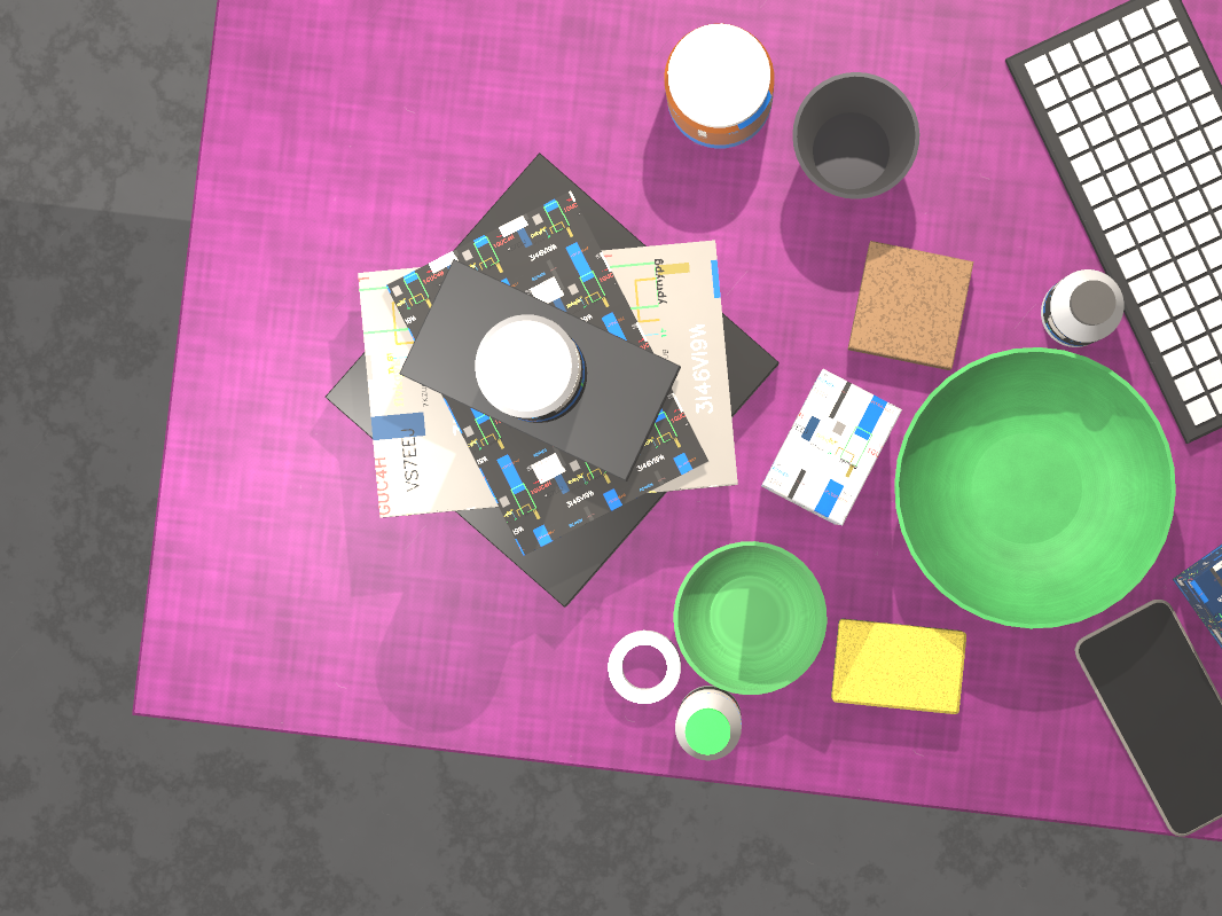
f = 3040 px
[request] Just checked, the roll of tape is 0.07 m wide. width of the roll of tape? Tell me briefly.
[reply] 0.07 m
